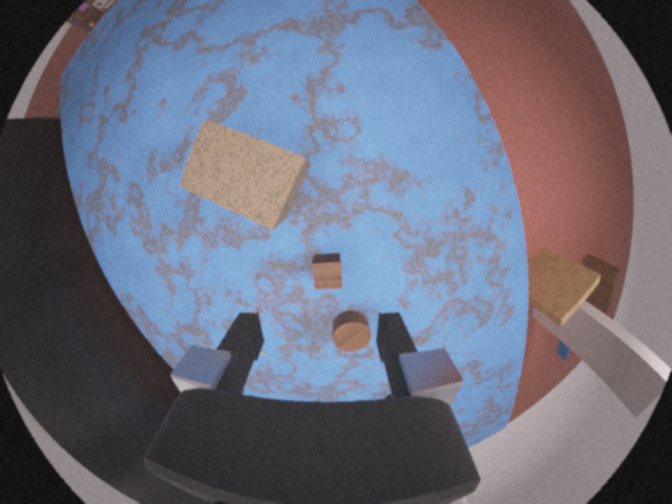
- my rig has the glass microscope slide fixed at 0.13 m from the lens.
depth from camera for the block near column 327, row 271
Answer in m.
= 0.205
